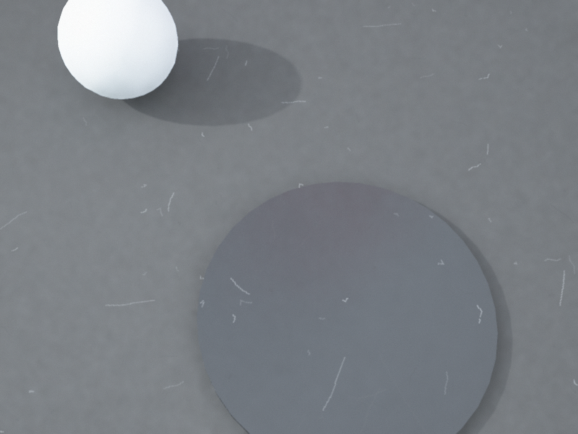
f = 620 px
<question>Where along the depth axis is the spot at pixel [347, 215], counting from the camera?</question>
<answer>22.1 cm</answer>
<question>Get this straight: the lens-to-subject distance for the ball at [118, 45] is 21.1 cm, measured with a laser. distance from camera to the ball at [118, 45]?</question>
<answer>21.1 cm</answer>
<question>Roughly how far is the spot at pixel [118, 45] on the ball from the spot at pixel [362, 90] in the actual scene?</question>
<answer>9.6 cm</answer>
